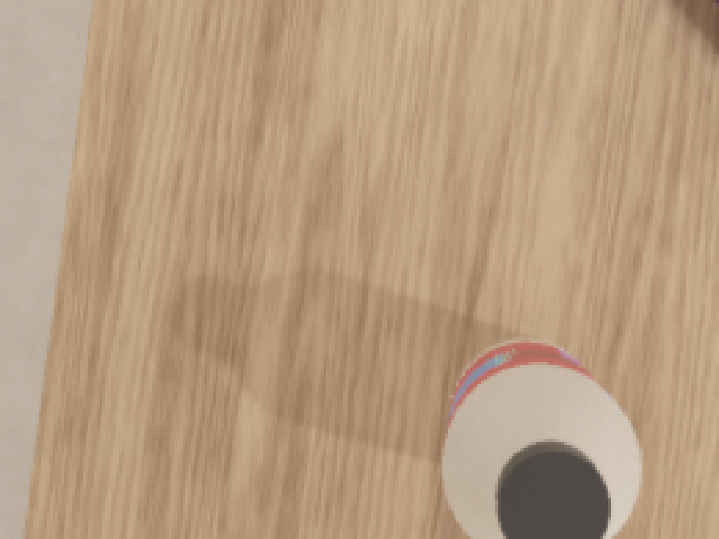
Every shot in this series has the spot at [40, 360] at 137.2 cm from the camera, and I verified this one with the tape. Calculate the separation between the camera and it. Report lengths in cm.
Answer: 137.2 cm
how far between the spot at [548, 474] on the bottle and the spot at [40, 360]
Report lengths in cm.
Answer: Approximately 123.8 cm
